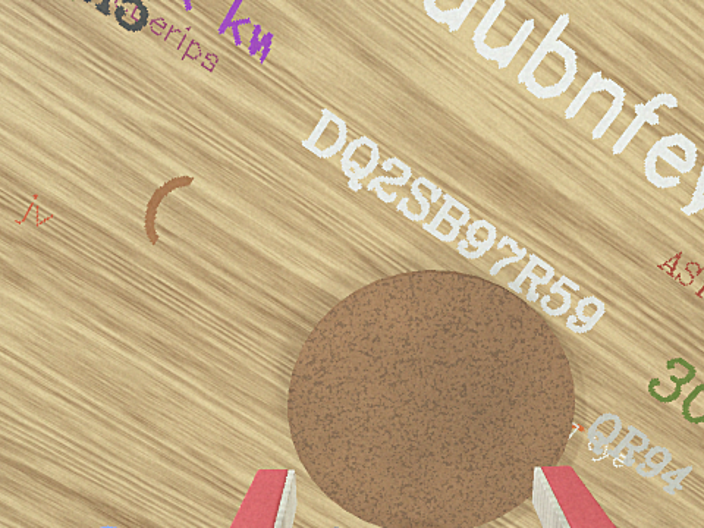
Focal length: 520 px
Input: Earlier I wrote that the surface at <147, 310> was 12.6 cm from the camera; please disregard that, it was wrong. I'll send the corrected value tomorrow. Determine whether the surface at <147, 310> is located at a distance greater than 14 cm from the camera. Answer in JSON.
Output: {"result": true}
